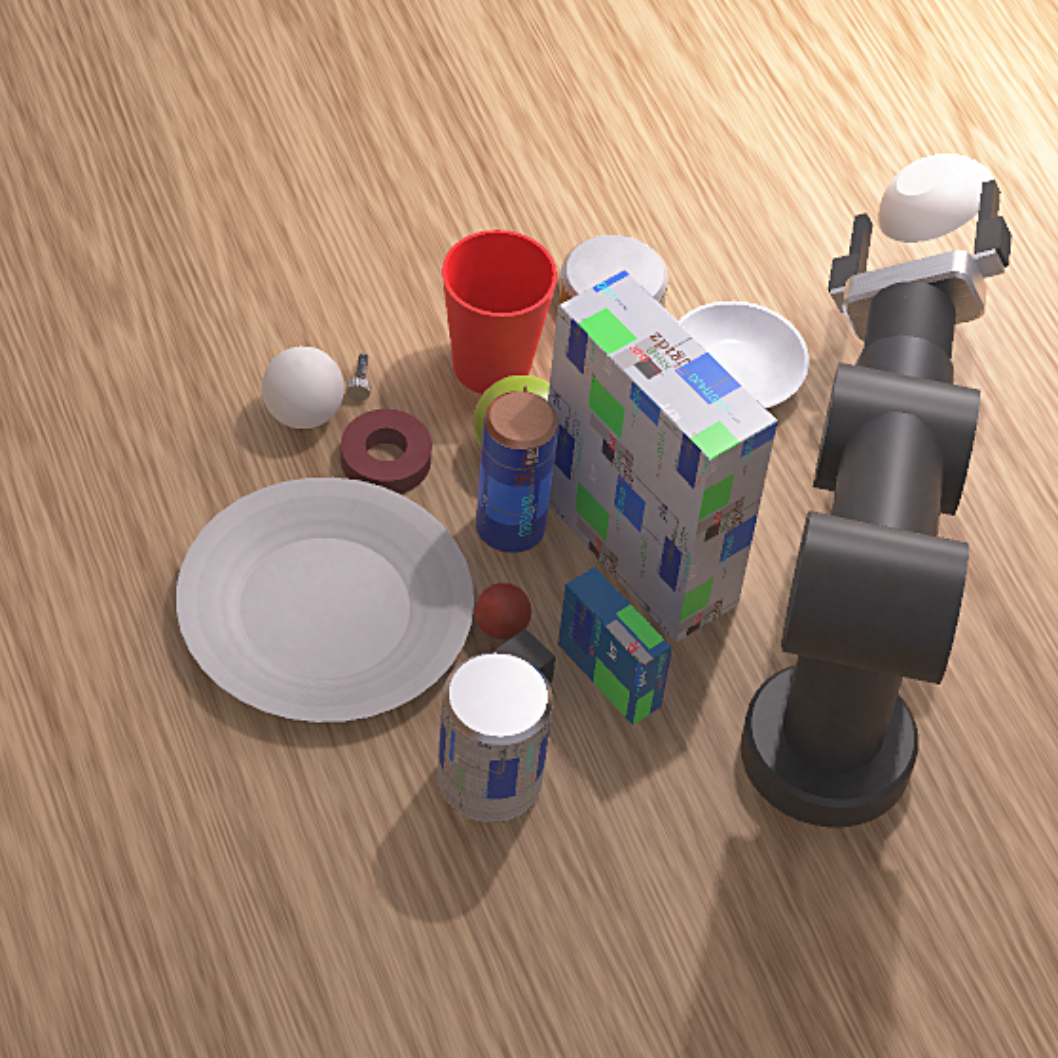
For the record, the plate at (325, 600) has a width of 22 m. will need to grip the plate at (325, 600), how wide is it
About 22 cm, going by the photo. Is 22 m a typo?
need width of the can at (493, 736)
7 cm
